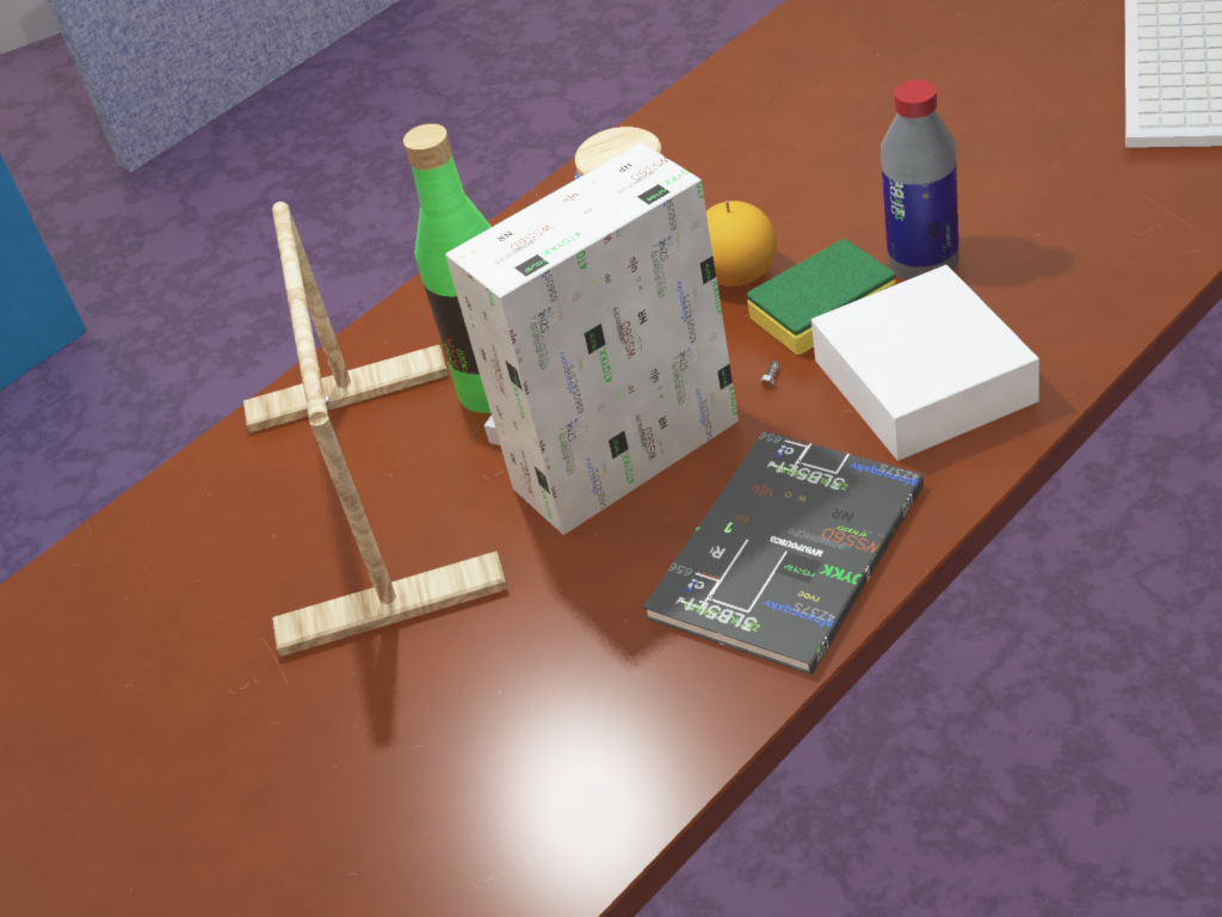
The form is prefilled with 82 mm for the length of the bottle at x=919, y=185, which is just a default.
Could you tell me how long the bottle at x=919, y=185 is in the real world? 152 mm
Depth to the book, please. 1148 mm
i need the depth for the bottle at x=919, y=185 1276 mm
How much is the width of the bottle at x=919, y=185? 53 mm
